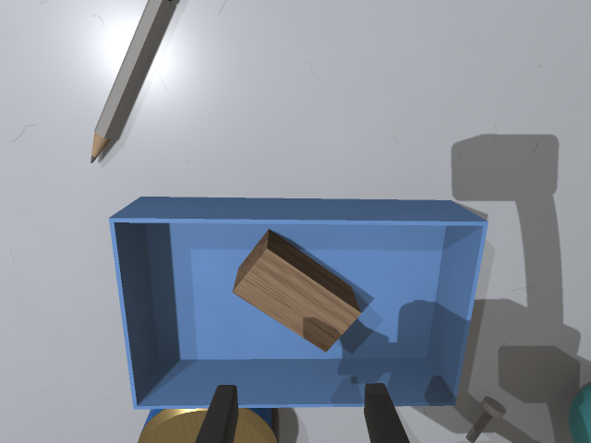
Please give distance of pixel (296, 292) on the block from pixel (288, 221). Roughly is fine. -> 4 cm
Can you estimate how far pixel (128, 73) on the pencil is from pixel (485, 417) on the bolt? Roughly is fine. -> 30 cm
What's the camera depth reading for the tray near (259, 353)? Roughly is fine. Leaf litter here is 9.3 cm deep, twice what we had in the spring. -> 24 cm
